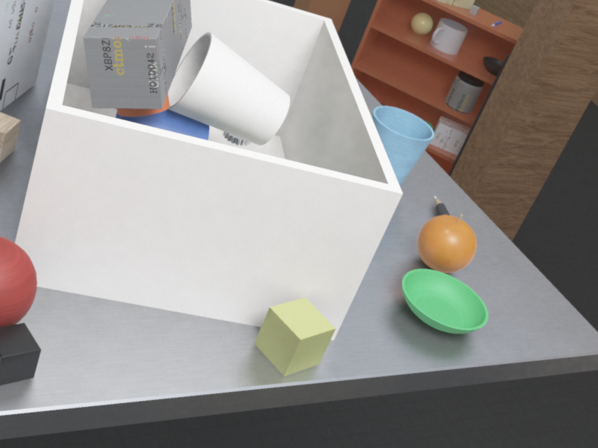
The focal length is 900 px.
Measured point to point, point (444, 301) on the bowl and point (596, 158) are 337 centimetres apart.
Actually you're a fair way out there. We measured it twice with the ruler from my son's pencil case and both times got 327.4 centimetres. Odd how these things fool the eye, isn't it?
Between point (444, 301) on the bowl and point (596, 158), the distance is 327.4 centimetres.
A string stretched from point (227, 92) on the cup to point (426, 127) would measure 32.4 centimetres.
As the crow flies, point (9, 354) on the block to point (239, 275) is 20.9 centimetres.
